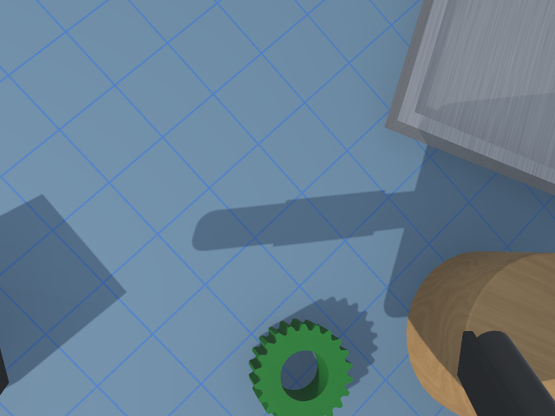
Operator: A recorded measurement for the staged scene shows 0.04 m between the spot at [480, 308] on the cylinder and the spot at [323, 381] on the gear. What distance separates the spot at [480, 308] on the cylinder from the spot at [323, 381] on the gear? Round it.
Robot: It comes to 0.04 m.
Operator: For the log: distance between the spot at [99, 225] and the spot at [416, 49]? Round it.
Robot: Straight line: 0.09 m.
